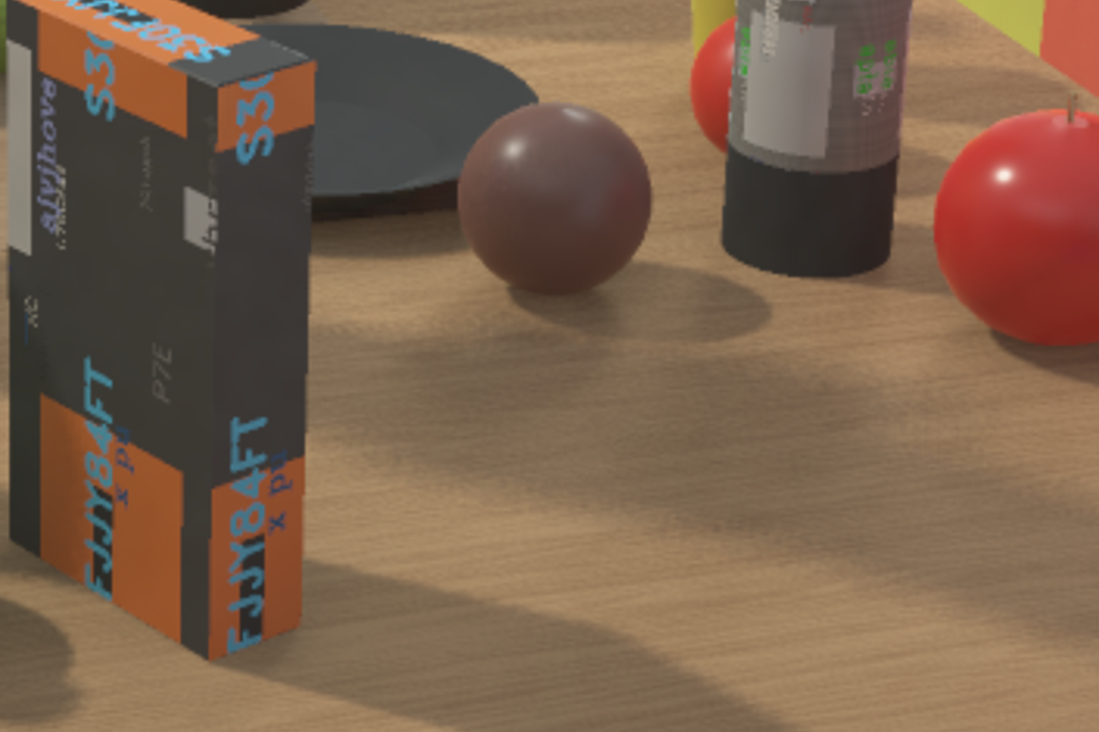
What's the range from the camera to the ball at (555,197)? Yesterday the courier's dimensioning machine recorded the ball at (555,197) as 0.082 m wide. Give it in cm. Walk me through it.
Actual size ≈ 8.2 cm (your figure)
Edge pixels: (459, 199), (652, 199)
Size in the image = 652 - 459 = 193 px
Focal length ≈ 3880 px
Distance from the camera = focal length × actual size / size in the image = 3880 × 8.2 / 193 = 164.8 cm
